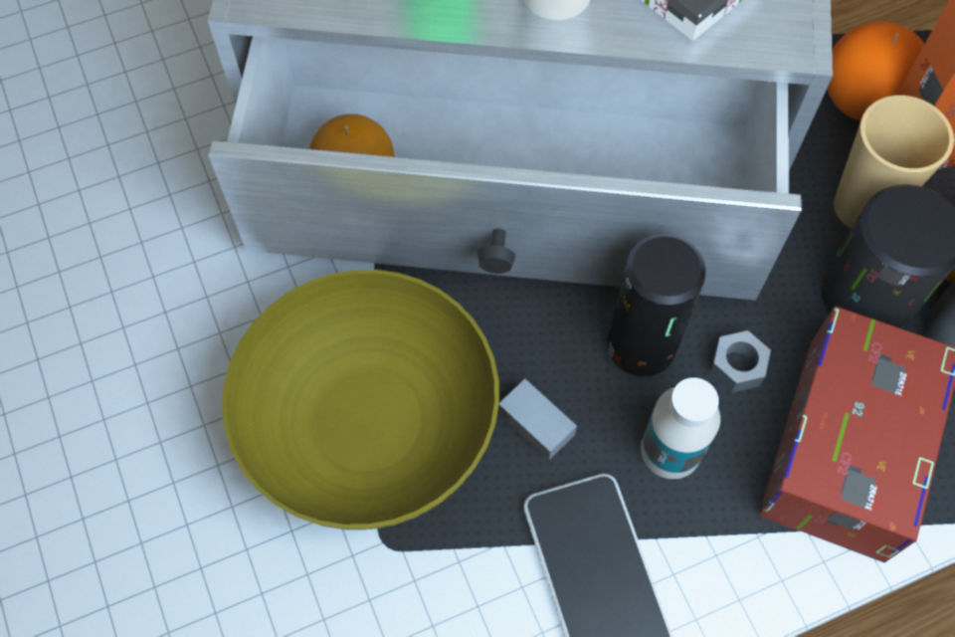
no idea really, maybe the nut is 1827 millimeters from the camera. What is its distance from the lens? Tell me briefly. It's about 853 millimeters away.
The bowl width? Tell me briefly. It's about 194 millimeters across.
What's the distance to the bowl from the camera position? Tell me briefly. I'd estimate 844 millimeters.
